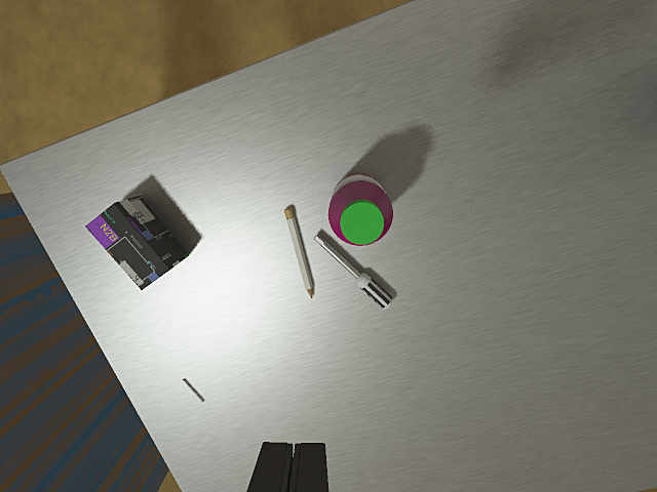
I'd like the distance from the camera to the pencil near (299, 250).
36.8 centimetres

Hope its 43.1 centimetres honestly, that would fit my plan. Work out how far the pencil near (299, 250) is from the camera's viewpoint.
36.8 centimetres

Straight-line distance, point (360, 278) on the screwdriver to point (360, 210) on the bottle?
12.3 centimetres

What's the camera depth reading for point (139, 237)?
33.4 centimetres

